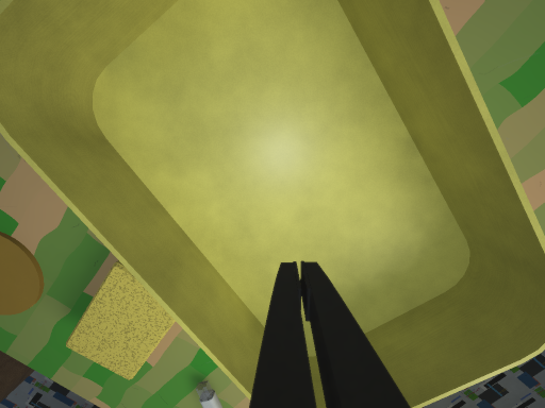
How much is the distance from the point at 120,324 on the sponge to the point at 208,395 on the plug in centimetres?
12
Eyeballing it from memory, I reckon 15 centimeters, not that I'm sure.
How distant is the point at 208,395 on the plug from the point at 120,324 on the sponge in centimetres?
12
